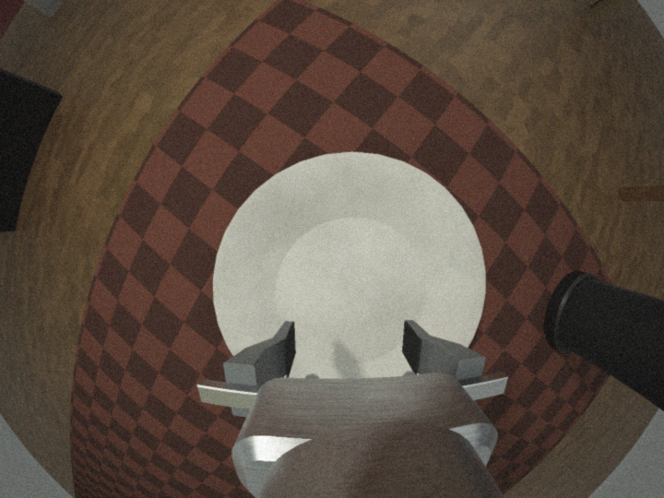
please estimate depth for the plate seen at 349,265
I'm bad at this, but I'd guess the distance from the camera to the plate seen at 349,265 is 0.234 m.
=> 0.199 m
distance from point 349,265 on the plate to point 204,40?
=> 1.077 m
